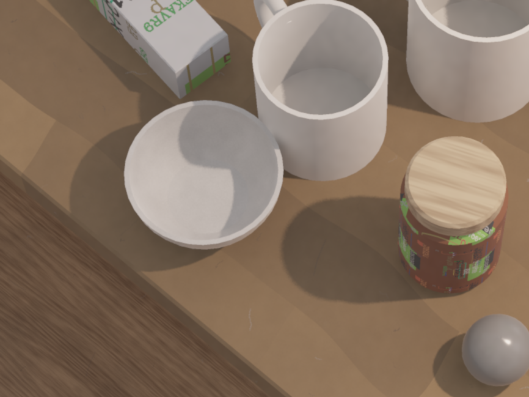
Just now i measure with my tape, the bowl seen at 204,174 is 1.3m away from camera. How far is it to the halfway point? That would be 0.65m.
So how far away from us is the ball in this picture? Depth: 1.22m.
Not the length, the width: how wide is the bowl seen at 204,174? 0.1m wide.
